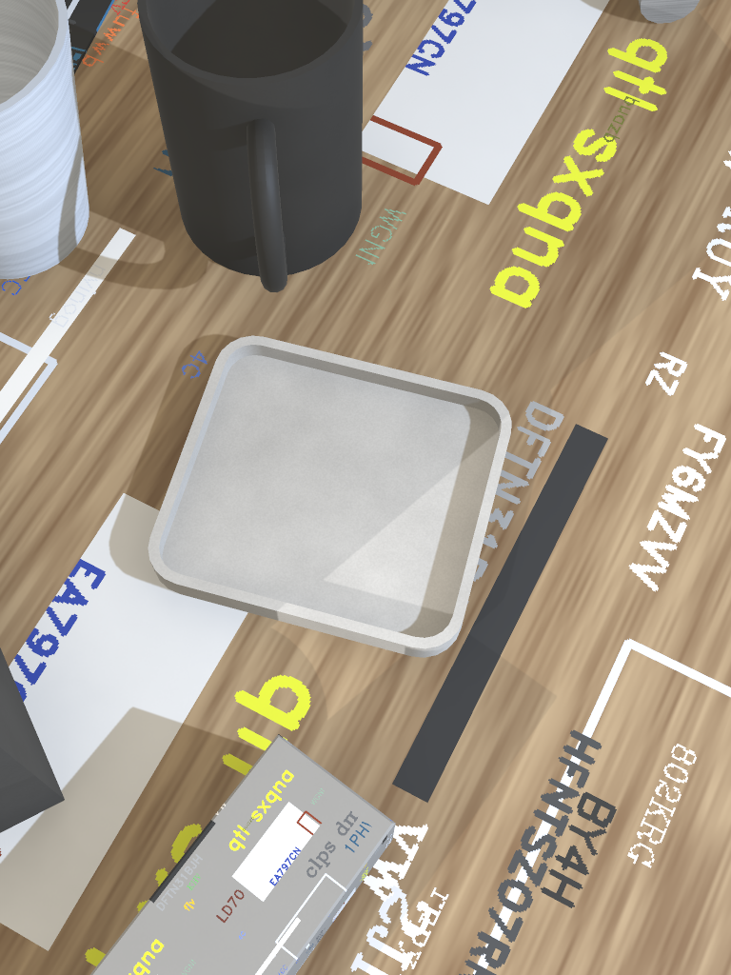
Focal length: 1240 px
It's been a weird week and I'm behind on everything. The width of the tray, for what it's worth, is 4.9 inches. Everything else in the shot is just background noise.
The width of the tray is 4.9 inches.
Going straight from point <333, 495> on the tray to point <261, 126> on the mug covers 5.7 inches.
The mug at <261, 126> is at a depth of 17.6 inches.
